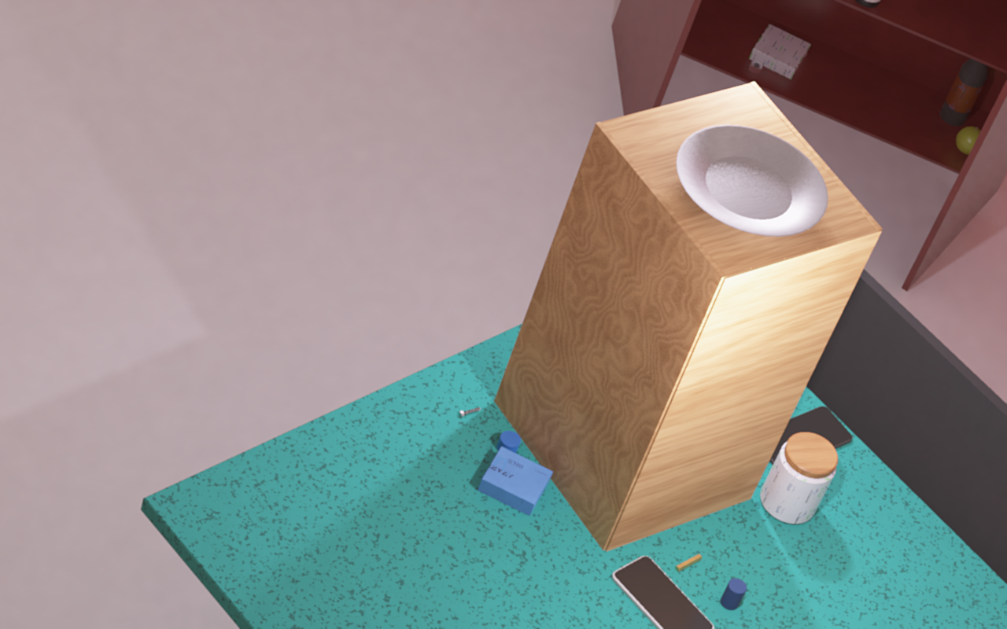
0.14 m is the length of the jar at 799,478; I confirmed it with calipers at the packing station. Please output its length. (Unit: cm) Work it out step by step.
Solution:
Real size ≈ 14.0 cm (as stated)
No estimate is needed, so the answer is 14.0 cm.
